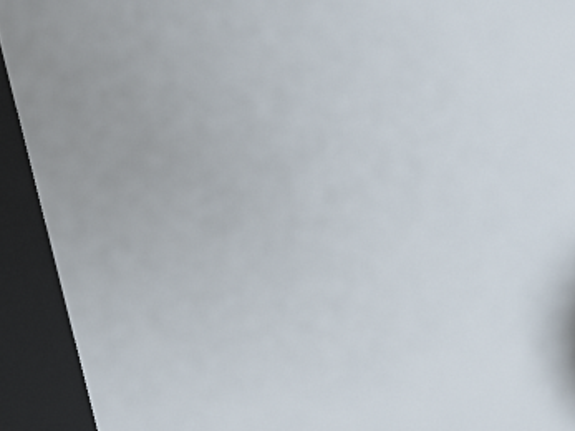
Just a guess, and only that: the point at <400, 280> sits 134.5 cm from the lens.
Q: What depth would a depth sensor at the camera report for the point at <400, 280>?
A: 17.7 cm
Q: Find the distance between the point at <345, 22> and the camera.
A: 16.9 cm
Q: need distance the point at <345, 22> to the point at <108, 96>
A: 3.9 cm
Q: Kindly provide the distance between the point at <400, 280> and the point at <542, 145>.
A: 3.2 cm
